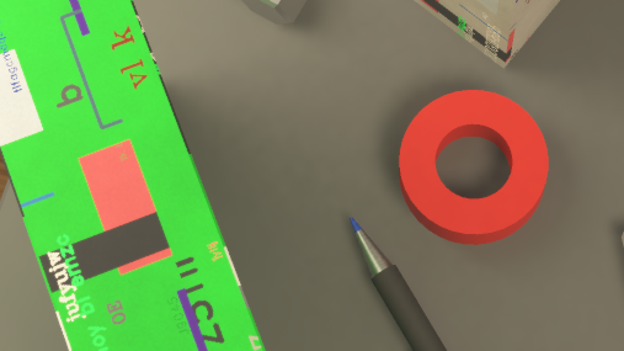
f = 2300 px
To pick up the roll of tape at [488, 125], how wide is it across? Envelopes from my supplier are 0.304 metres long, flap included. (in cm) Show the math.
Depth ≈ 95.0 cm
Endpoints: (399, 167), (547, 167)
Apparent size = 547 − 399 = 148 px
Actual size = depth × apparent size ÷ focal length = 95.0 × 148 ÷ 2300 = 6.1 cm
